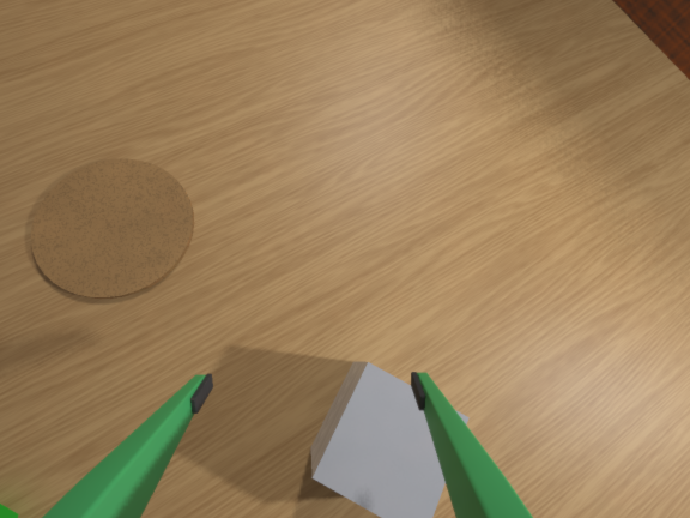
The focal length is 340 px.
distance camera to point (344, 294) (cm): 23
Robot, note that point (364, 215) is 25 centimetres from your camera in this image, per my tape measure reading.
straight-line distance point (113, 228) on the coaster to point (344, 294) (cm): 16
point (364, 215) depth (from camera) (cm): 25
